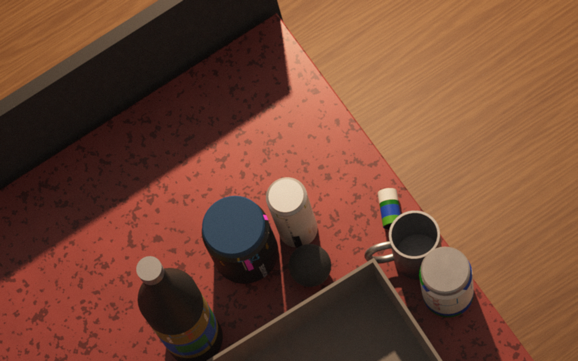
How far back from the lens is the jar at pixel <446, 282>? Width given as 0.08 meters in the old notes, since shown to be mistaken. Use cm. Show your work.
Physical size ≈ 6.6 cm
Edge pixels: (421, 285), (472, 278)
Size in the image = √((472 - 421)² + (285 - 278)²) = 51 px
Focal length ≈ 1670 px
Distance = focal length · physical size / size in the image = 1670 · 6.6 / 51 = 216.1 cm
